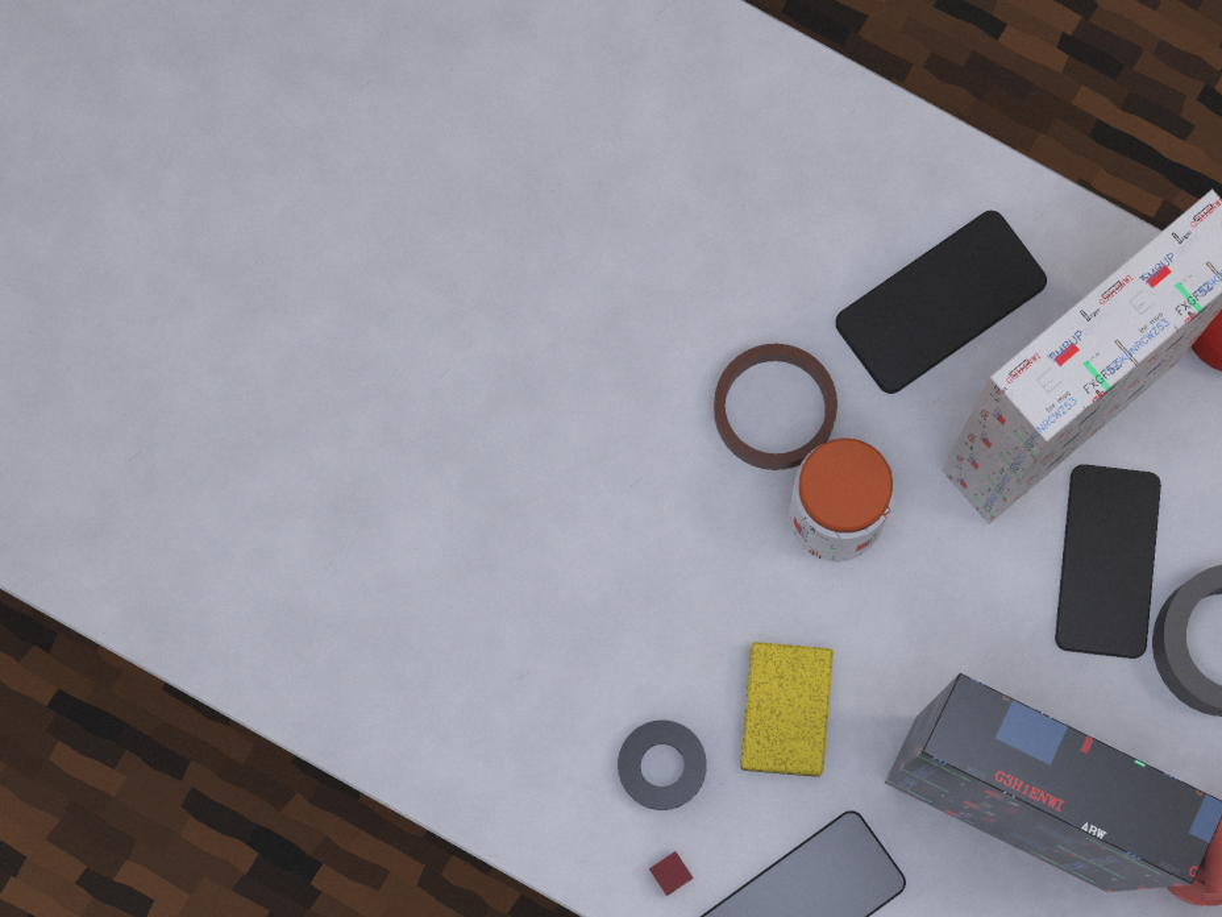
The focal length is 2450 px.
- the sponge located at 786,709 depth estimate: 1.79 meters.
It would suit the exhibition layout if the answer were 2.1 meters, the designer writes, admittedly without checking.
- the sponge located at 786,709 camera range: 1.79 meters.
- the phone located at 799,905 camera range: 1.79 meters.
